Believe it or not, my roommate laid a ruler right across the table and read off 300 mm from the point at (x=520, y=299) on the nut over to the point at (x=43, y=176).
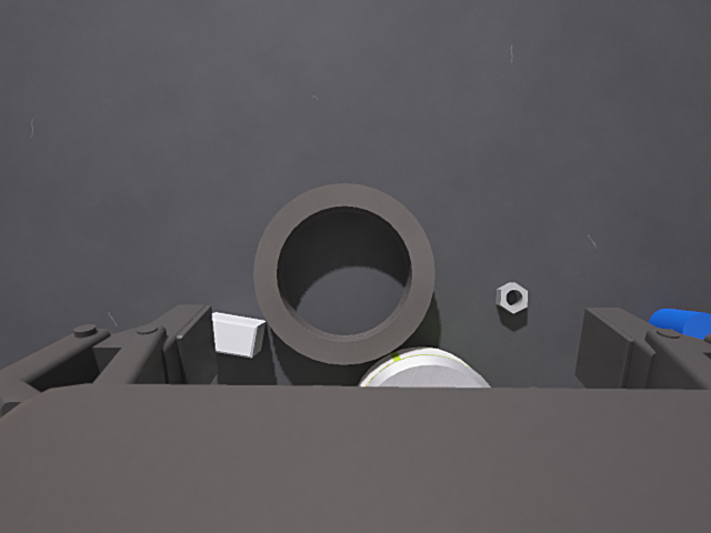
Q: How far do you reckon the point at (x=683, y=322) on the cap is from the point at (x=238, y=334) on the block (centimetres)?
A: 24.8 cm
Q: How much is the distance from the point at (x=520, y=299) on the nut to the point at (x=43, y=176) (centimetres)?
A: 30 cm
